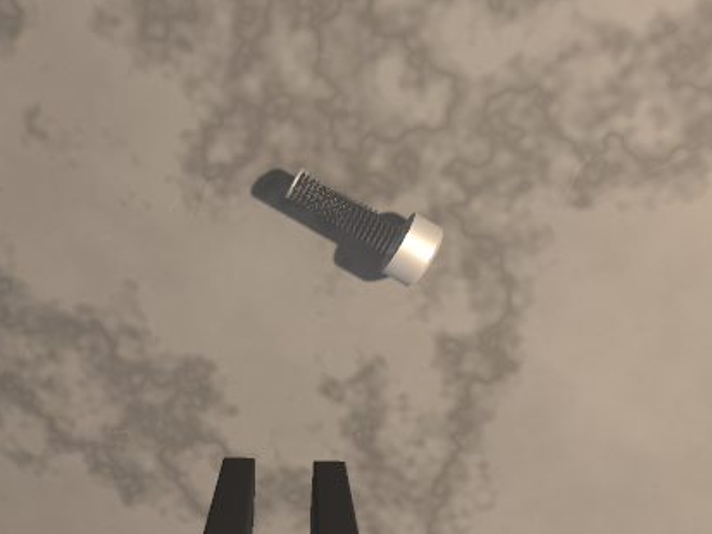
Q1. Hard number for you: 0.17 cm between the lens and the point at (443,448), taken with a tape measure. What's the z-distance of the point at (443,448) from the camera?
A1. About 35.7 cm, going by the photo. Is 0.17 cm a typo?

